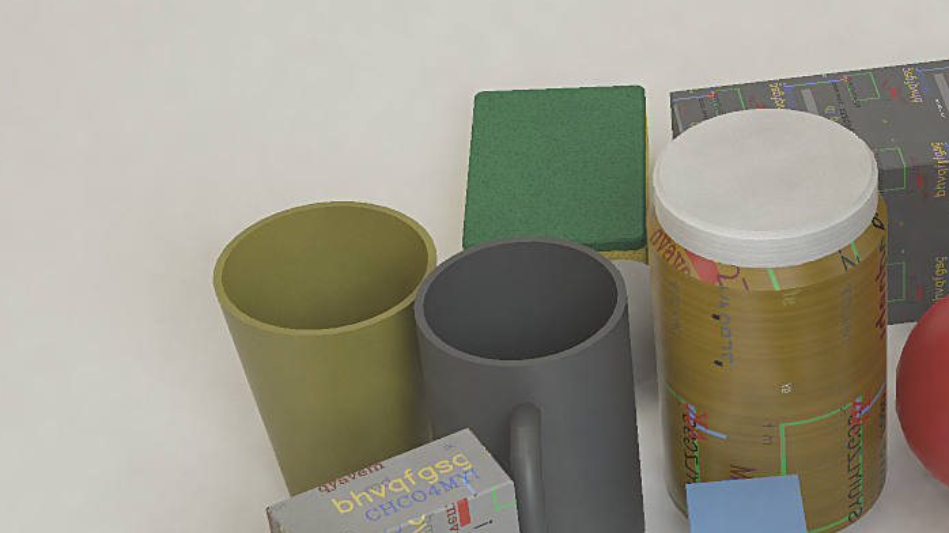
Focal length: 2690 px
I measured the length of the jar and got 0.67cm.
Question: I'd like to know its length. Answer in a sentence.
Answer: That 0.67cm doesn't fit this picture. I'd estimate 12cm.

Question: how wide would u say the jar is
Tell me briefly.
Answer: Close to 8cm.

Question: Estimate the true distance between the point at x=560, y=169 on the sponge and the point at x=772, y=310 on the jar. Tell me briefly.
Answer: Just about 22cm.

